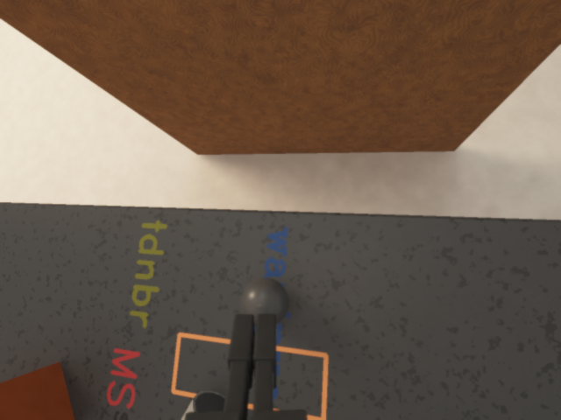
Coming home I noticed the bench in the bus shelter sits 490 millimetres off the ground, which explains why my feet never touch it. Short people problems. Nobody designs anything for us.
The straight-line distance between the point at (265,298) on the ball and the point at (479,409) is 133 millimetres.
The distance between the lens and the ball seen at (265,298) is 169 millimetres.
